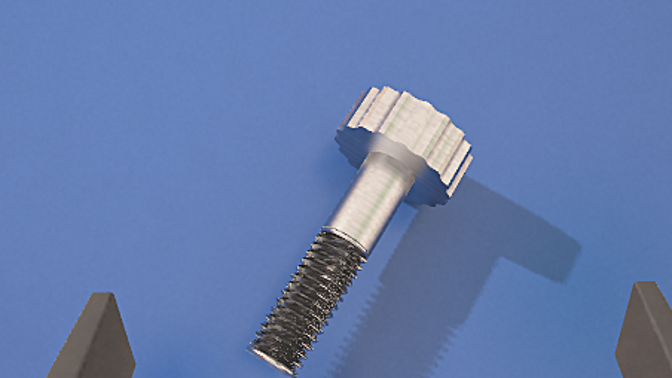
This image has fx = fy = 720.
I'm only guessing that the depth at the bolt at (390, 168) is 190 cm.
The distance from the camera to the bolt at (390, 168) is 25.1 cm.
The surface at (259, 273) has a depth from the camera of 26.7 cm.
